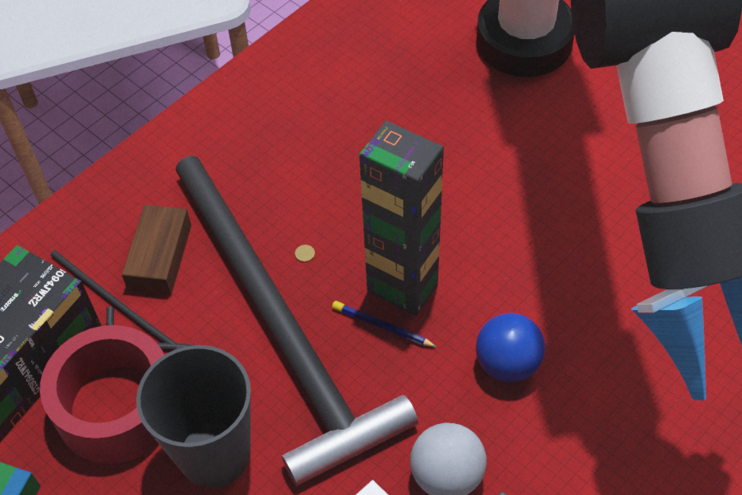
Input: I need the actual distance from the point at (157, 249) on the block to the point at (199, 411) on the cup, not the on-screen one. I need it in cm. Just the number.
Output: 16.6
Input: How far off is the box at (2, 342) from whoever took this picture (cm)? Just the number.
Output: 87.9
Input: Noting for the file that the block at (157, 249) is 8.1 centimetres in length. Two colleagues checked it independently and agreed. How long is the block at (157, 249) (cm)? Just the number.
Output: 8.1
